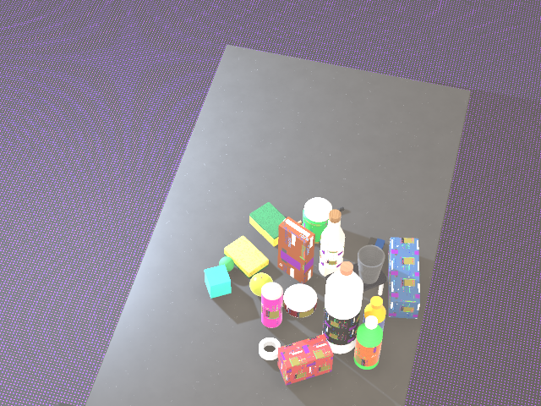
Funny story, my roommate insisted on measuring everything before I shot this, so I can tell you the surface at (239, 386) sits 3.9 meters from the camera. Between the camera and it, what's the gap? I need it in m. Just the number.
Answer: 3.9
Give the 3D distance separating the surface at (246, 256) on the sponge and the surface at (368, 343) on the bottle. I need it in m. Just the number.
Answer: 0.6
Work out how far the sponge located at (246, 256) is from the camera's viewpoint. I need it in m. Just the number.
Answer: 4.2
